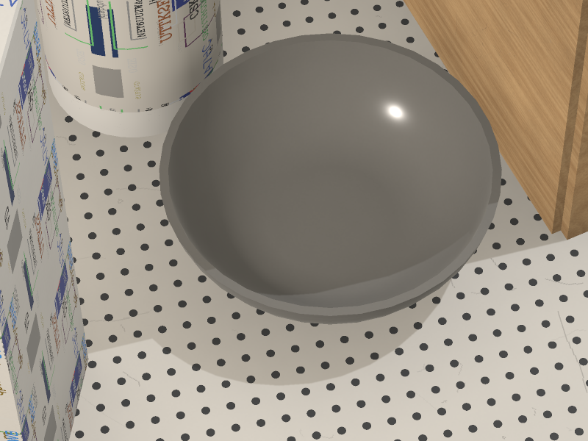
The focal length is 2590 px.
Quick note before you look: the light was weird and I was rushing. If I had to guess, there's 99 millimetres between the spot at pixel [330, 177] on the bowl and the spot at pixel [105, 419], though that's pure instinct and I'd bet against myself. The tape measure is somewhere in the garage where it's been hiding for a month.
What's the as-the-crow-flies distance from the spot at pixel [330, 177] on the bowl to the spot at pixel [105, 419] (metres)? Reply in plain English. That's roughly 0.118m.
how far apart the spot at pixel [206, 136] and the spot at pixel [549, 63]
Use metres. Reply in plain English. I'd say 0.128m.
